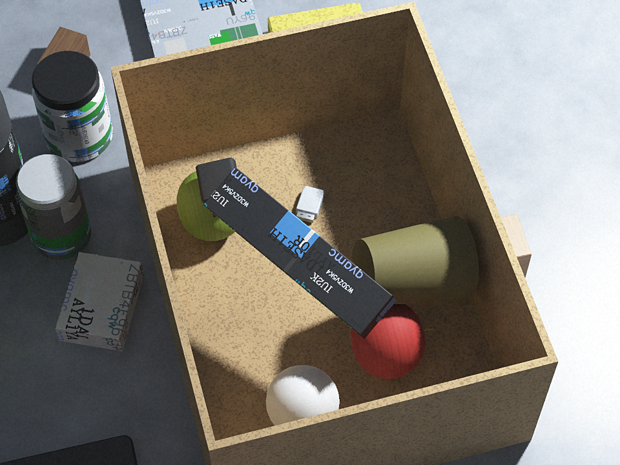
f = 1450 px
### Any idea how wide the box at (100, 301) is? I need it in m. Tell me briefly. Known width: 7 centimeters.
In reality, the box at (100, 301) is 0.07 meters wide.

